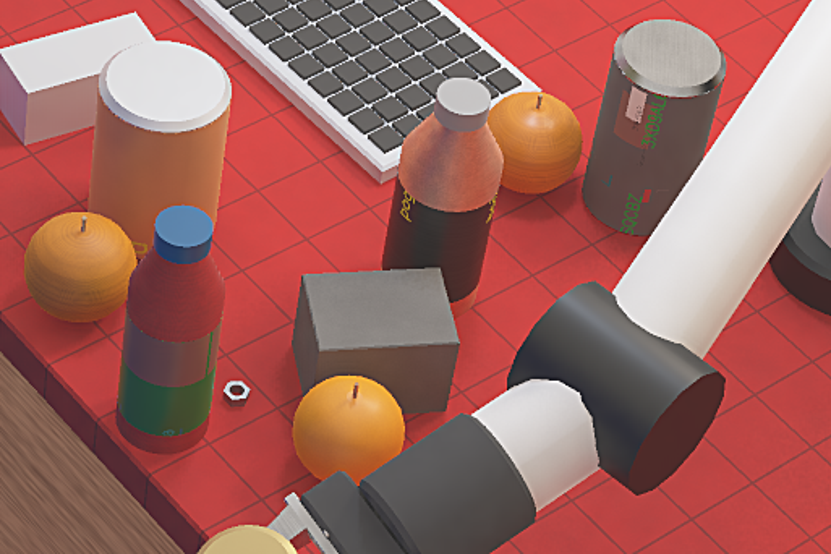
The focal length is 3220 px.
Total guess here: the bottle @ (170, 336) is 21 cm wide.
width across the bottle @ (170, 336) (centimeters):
5
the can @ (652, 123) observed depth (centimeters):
185
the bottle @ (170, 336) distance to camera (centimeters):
168
